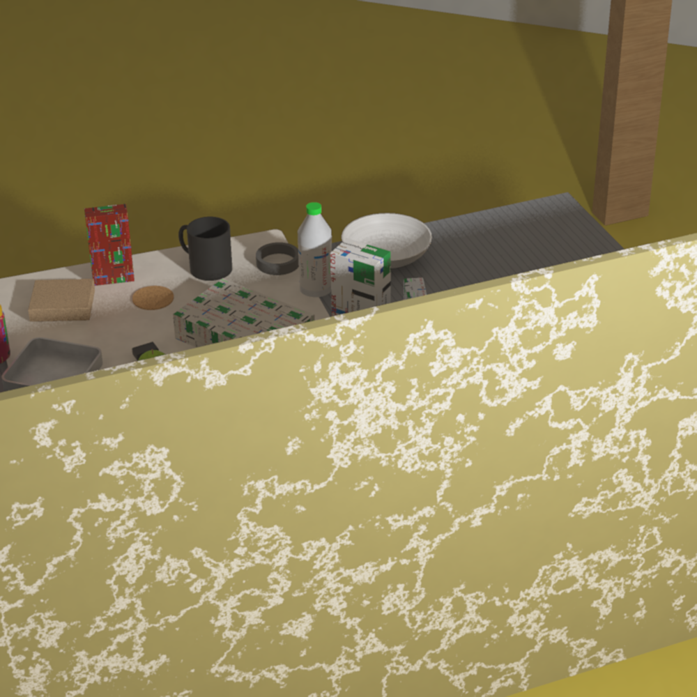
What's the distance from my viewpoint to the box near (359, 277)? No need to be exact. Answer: 3.2 metres, roughly.
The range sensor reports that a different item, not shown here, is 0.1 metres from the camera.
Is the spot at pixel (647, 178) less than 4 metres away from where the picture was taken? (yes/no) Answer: No.
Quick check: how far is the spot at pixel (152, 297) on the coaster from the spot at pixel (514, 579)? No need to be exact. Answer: 0.9 metres
